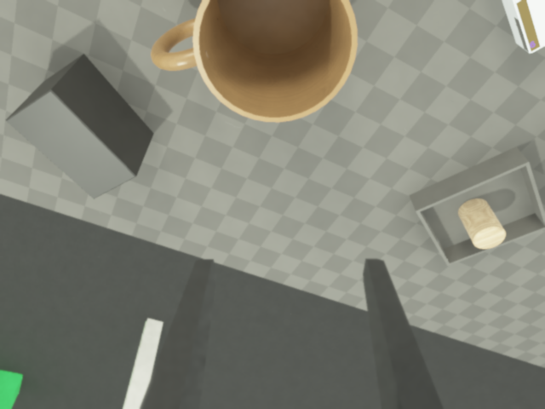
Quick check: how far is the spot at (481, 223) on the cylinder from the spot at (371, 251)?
around 122 millimeters
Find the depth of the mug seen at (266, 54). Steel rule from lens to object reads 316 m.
It looks closer to 316 millimeters, so I'd double-check that 316 m.
